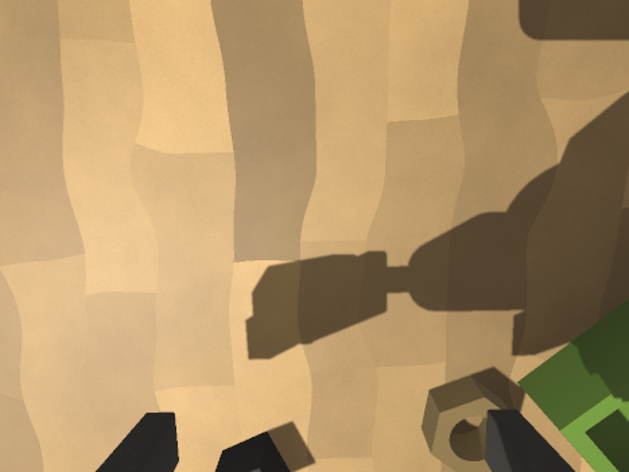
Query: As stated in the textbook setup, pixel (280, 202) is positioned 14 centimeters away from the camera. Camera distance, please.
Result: The depth is 14 centimeters.
